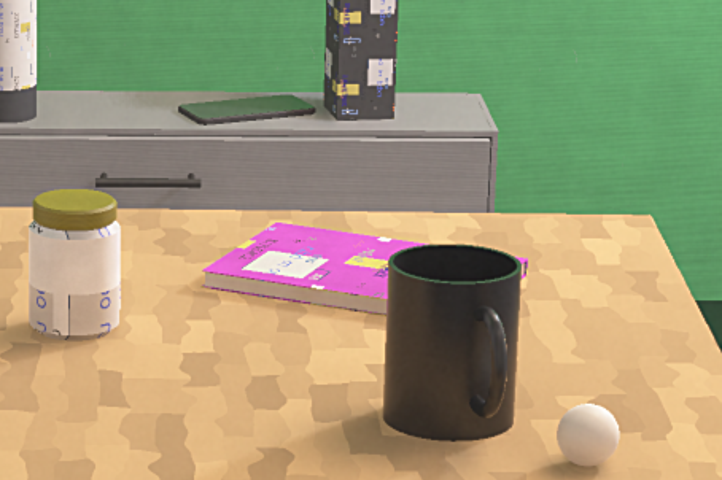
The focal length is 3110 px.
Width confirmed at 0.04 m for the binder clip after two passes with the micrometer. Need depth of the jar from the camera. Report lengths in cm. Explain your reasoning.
Real span ~ 6.3 cm
Endpoints: (29, 264), (118, 264)
Apparent span = 118 - 29 = 89 px
Distance = focal length * real span / apparent span = 3110 * 6.3 / 89 = 220.1 cm
